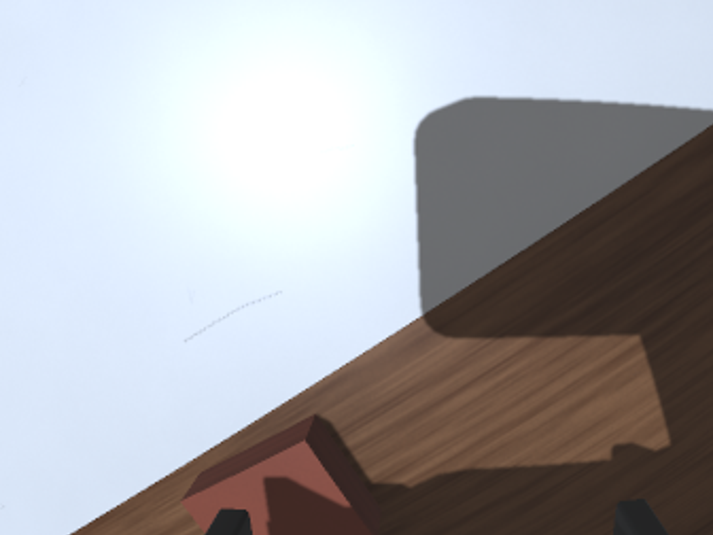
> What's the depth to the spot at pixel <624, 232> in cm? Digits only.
11.4
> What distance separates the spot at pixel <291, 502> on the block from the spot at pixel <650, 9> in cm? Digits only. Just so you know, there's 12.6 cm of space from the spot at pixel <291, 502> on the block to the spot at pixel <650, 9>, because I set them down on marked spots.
12.6
